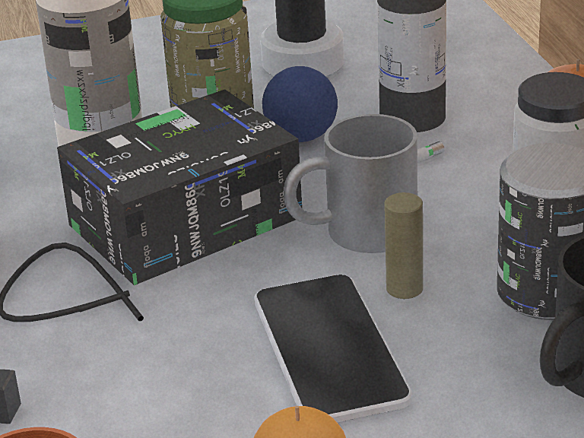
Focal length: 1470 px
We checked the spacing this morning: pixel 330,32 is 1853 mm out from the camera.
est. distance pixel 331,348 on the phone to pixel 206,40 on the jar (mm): 438
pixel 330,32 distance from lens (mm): 1853
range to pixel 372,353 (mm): 1346
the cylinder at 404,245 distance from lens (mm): 1400
